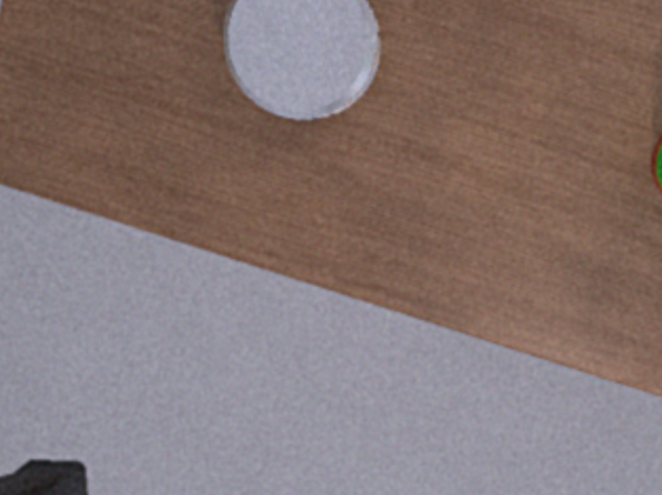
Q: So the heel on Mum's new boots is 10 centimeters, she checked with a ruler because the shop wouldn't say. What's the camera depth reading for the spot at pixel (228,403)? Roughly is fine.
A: 128 centimeters.
